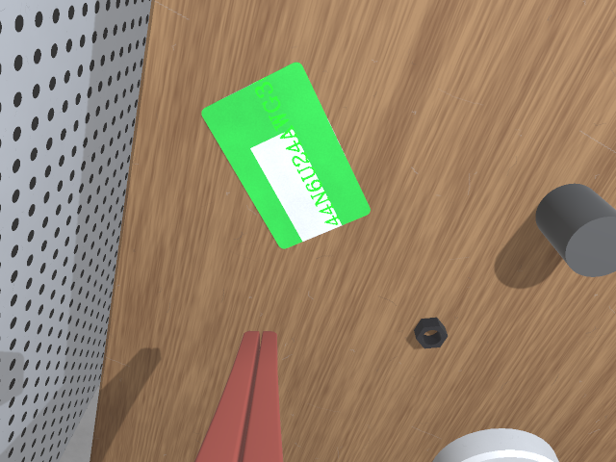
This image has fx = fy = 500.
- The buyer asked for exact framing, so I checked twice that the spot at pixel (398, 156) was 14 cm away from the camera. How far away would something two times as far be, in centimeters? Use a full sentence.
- Going by the figure you gave, it's 28 cm.
